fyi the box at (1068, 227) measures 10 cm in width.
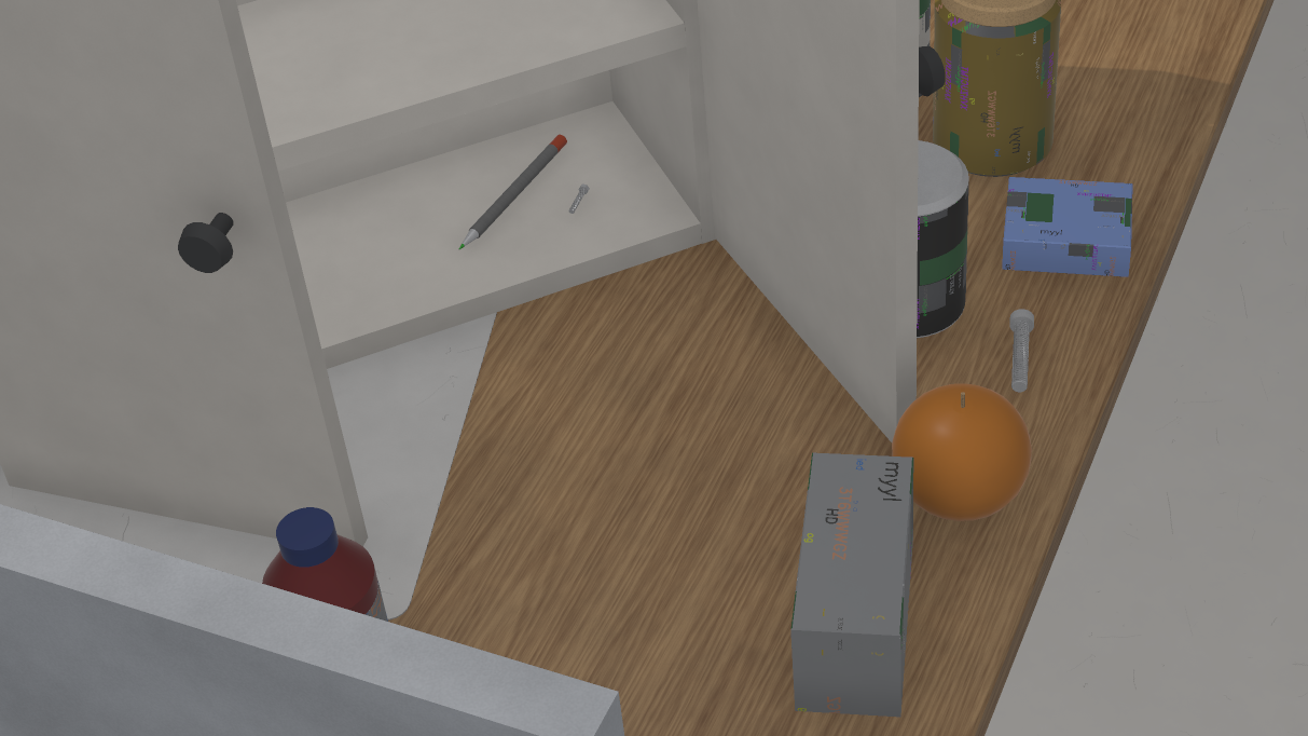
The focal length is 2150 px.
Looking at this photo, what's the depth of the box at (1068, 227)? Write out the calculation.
Physical span = 10.0 cm (as stated)
Opposite edges: (1005, 223), (1130, 230)
Span in the image = √((1130 − 1005)² + (230 − 223)²) = 125 px
Depth = focal length × physical span ÷ span in the image = 2150 × 10.0 ÷ 125 = 172.0 cm
